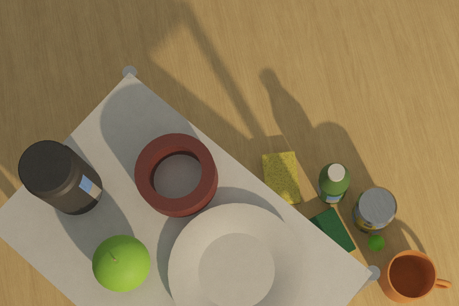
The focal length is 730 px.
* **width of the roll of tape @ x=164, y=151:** 112mm
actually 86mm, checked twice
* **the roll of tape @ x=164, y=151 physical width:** 86mm
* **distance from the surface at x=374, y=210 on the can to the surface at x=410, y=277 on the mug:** 131mm
